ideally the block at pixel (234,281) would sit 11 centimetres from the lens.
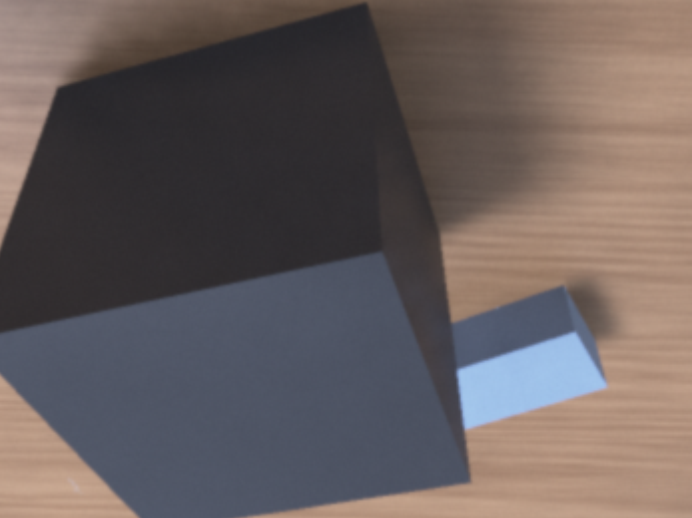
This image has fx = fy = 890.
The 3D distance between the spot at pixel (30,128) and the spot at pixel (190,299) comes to 5.1 centimetres.
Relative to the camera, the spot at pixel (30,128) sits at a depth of 11.9 centimetres.
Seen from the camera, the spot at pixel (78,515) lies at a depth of 19.6 centimetres.
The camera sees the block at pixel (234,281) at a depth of 8 centimetres.
